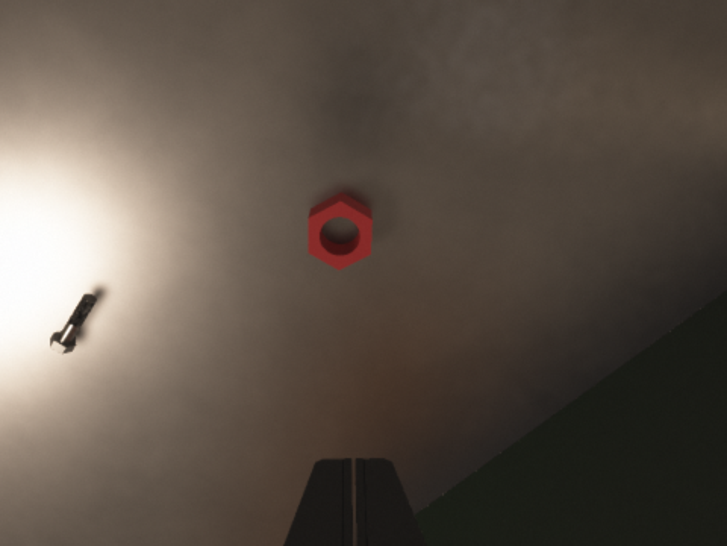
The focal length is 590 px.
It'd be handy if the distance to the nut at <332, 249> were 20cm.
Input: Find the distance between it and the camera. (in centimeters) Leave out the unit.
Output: 30.8
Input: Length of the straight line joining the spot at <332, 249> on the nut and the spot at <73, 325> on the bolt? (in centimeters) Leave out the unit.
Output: 15.3
